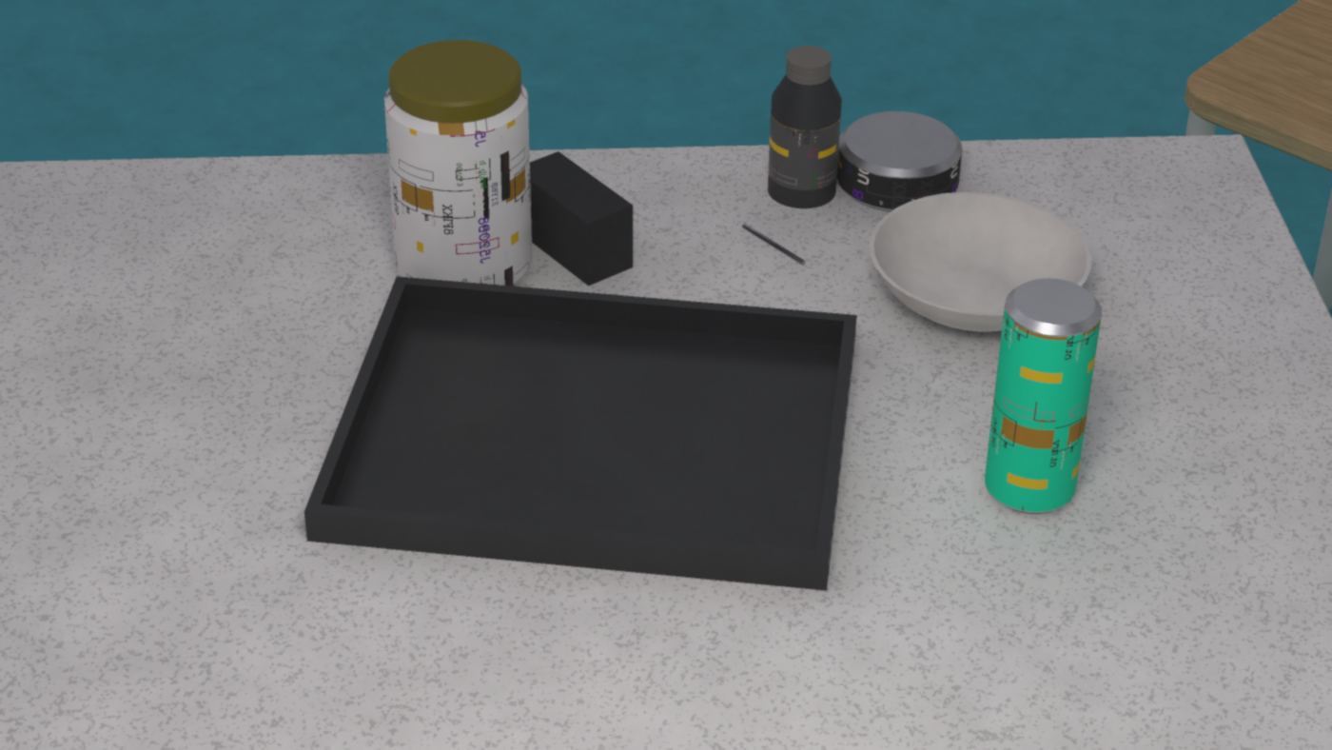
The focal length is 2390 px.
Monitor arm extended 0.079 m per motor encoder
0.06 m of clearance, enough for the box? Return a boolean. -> False
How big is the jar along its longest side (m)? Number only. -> 0.15
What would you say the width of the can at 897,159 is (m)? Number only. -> 0.08
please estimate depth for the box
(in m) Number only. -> 1.53
